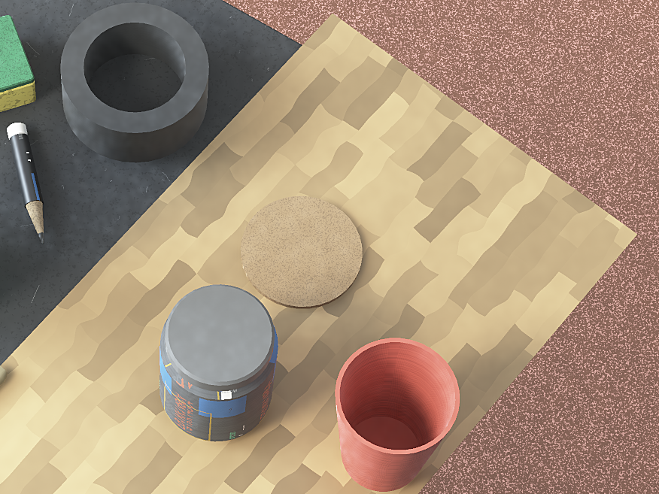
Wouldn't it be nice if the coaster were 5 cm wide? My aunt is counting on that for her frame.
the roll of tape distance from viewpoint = 180 cm
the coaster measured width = 9 cm
